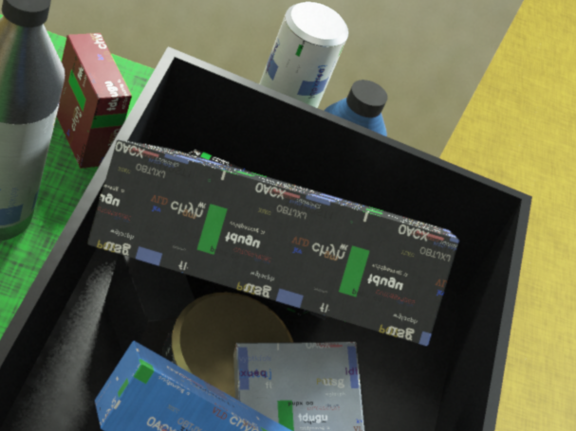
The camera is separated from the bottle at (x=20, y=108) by 33.1 inches.
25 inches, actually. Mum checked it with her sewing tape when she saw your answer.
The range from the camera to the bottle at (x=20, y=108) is 25 inches.
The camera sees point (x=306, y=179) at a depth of 29.7 inches.
